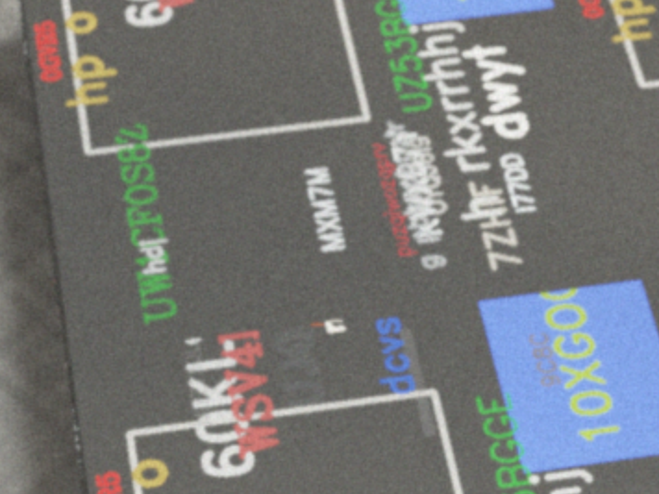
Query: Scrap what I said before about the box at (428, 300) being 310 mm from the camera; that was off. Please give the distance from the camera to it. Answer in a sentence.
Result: Along the camera's viewing axis, the box at (428, 300) is 372 mm out.
